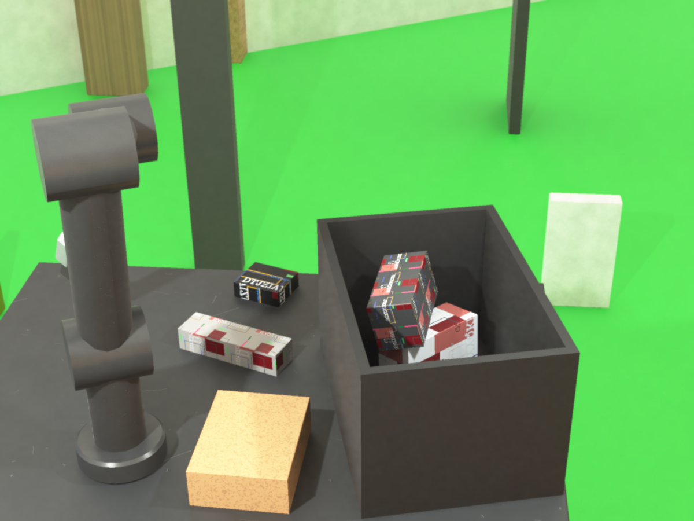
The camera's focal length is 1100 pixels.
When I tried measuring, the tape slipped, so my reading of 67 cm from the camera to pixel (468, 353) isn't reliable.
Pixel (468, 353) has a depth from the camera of 157 cm.
